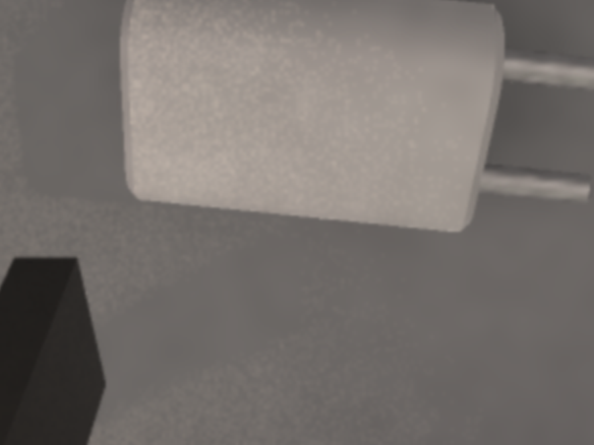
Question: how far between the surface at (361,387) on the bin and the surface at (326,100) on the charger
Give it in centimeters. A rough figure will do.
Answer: around 8 centimeters

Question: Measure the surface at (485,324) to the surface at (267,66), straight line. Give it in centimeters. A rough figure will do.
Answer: around 7 centimeters

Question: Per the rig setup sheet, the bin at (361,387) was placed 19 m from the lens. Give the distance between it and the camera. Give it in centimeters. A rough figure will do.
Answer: I think there's been a mix-up: it looks like 19 centimeters, not 19 m.

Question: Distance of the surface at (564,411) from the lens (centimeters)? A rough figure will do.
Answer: around 19 centimeters

